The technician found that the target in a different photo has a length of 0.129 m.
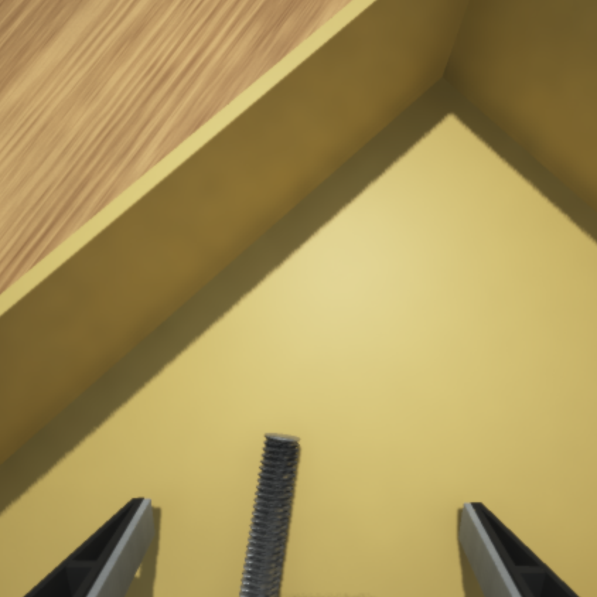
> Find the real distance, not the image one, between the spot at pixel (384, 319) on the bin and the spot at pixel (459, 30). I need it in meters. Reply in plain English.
Straight line: 0.1 m.
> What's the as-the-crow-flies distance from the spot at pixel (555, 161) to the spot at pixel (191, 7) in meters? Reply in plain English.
approx 0.158 m
